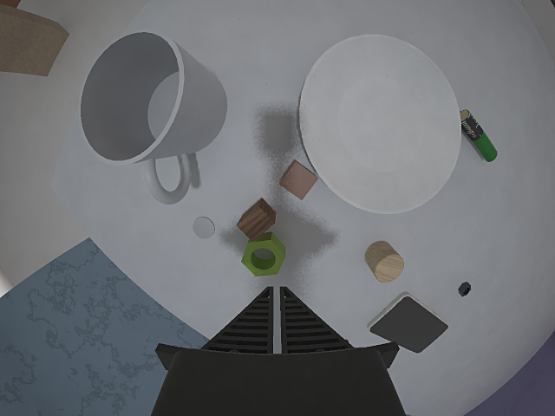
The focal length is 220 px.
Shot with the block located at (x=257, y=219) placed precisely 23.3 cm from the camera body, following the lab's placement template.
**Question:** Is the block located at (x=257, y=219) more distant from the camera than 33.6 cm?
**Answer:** no

